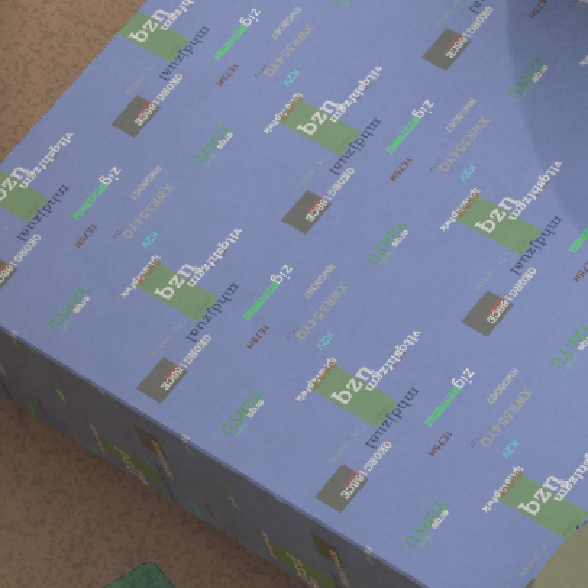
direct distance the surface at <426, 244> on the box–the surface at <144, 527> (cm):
13
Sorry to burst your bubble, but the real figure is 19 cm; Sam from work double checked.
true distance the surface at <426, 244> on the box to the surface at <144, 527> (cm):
19
